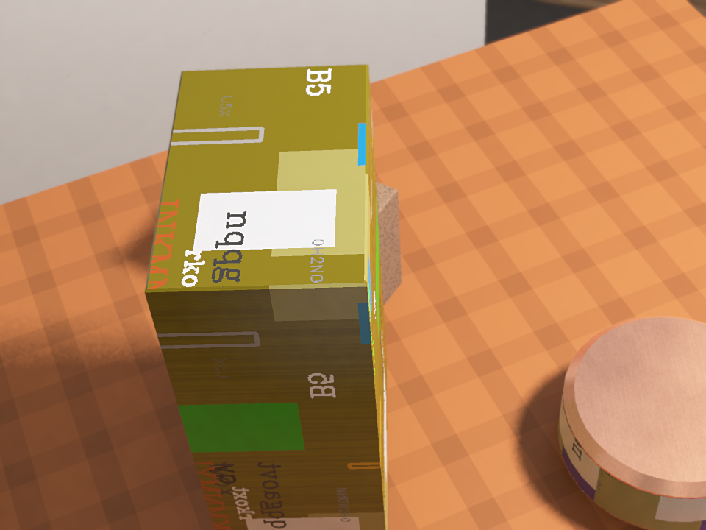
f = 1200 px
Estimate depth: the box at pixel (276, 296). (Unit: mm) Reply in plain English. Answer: The box at pixel (276, 296) sits about 343 millimeters away.
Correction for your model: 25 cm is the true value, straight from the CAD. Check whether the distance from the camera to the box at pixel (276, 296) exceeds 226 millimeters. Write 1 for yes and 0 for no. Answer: 1
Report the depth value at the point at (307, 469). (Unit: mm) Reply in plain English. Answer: Depth: 301 millimeters.
